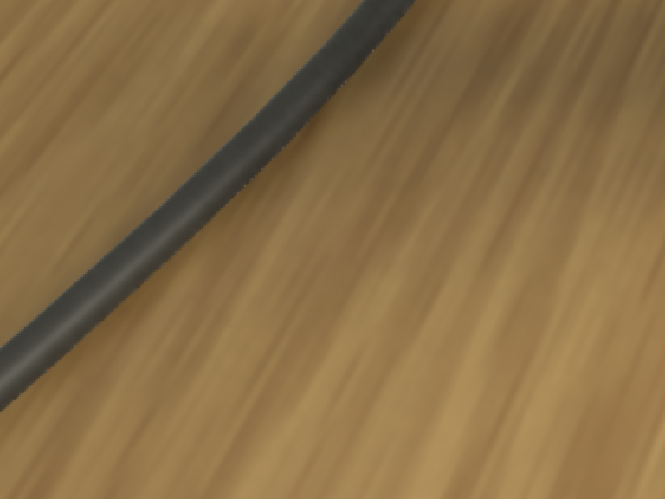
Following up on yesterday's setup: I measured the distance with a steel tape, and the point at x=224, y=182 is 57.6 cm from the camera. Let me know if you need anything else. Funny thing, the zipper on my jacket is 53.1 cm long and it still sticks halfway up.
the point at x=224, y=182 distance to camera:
57.6 cm.
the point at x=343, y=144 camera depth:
60.1 cm.
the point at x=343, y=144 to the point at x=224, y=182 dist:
3.5 cm.
